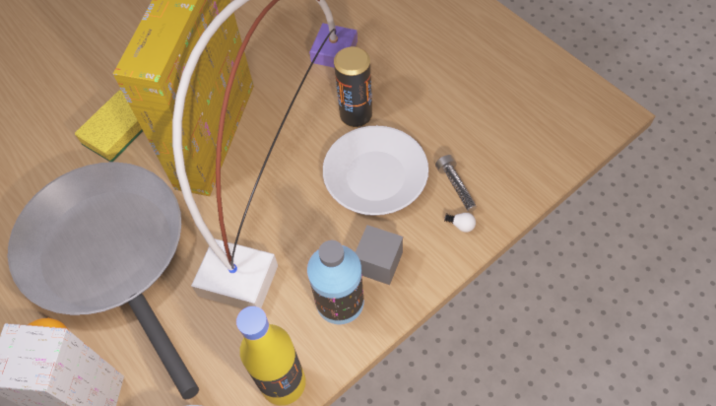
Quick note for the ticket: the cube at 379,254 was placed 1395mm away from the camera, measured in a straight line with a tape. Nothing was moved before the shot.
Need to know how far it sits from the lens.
1395mm
